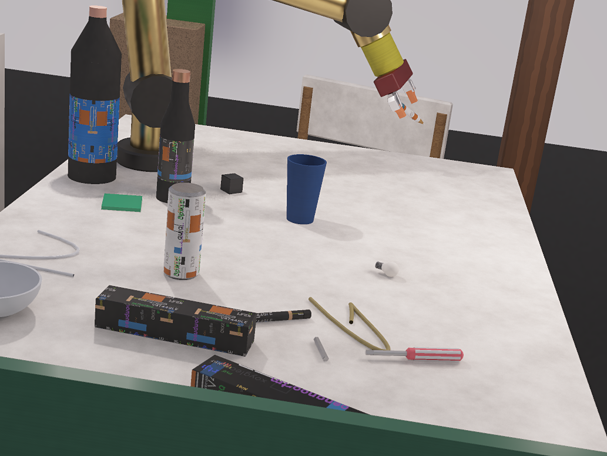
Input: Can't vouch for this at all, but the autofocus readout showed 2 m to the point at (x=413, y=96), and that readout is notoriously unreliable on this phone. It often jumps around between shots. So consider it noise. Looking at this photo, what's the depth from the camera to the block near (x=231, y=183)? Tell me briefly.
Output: Around 1.736 m.
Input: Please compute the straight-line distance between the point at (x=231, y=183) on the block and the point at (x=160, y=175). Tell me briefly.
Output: Around 0.147 m, point to point.
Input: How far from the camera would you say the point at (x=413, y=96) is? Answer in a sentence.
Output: I'd say 2.031 m.
